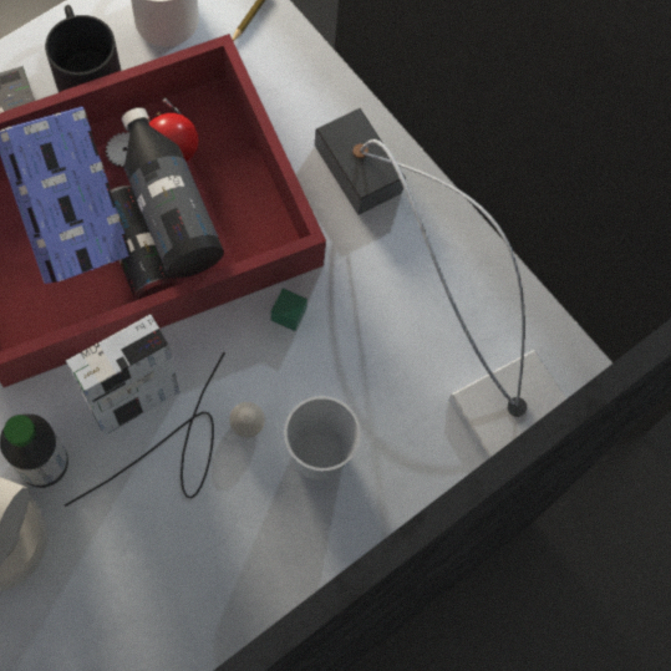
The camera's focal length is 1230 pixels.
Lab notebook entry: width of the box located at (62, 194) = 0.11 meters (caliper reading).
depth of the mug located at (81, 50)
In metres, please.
The depth is 1.67 meters.
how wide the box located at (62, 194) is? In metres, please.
No need to estimate: it's 0.11 meters.
